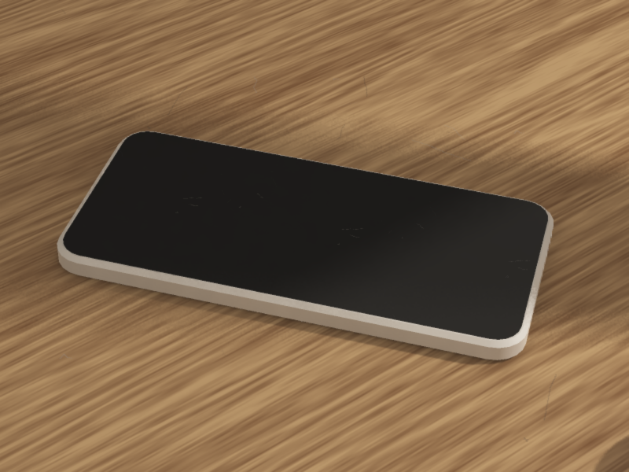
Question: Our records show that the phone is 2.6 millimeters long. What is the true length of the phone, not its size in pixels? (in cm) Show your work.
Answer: 2.6 millimeters can't be right, so I'll go by the picture.
Distance from the camera ≈ 48.7 cm
Edges: (87, 193), (539, 286)
Size in the image = √((539 − 87)² + (286 − 193)²) = 461 px
Focal length ≈ 1520 px
Actual size = distance from the camera × size in the image ÷ focal length = 48.7 × 461 ÷ 1520 = 14.8 cm
